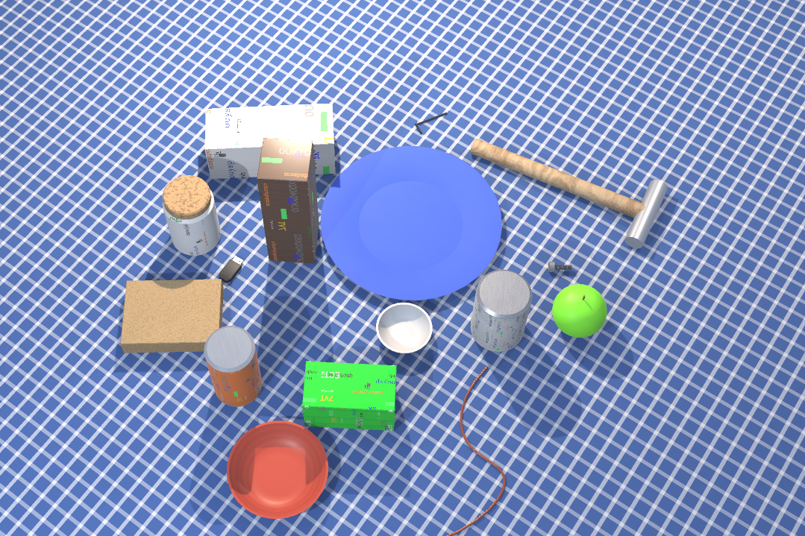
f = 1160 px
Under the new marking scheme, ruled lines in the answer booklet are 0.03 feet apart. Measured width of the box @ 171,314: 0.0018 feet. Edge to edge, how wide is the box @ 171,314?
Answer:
Roughly 0.5 feet. The 0.0018 feet figure must have the wrong number or unit.
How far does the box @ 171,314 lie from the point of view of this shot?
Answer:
Somewhere near 5.3 feet.
